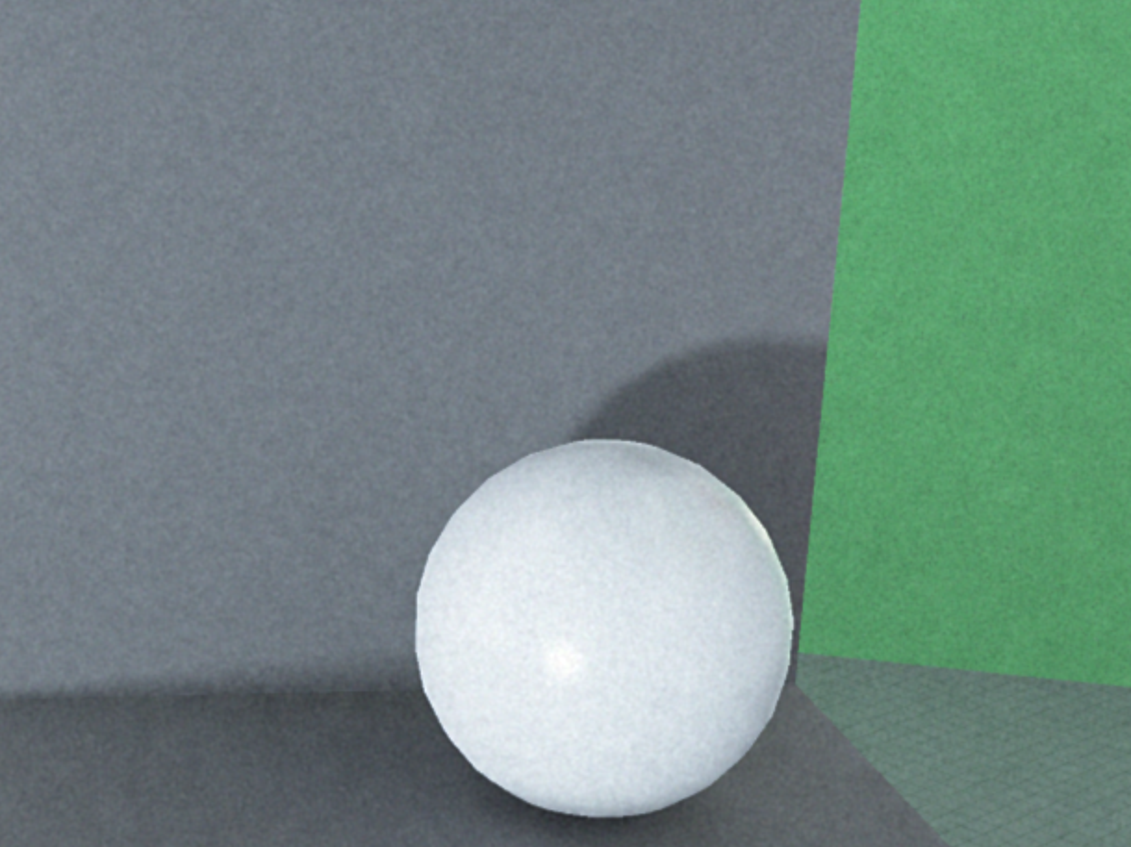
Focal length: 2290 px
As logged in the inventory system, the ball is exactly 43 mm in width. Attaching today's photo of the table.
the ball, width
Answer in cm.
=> 4.3 cm
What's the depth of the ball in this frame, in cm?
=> 24.9 cm
